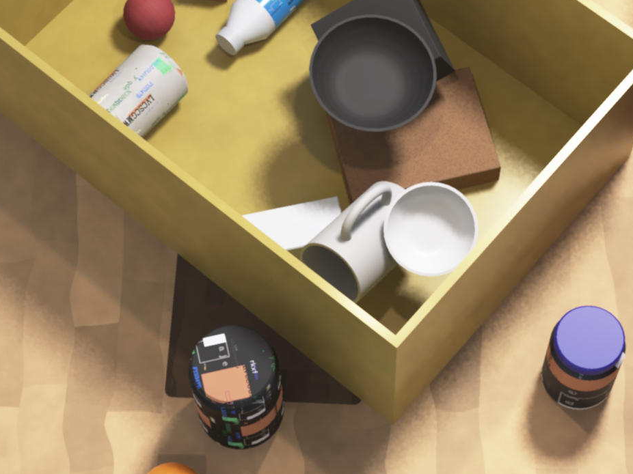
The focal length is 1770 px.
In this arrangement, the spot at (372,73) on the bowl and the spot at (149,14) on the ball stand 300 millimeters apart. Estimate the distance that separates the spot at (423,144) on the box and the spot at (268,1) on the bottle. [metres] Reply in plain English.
0.26m
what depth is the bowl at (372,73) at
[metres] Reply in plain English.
That's 1.98m.
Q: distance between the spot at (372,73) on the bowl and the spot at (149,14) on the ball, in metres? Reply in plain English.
Straight line: 0.3m.
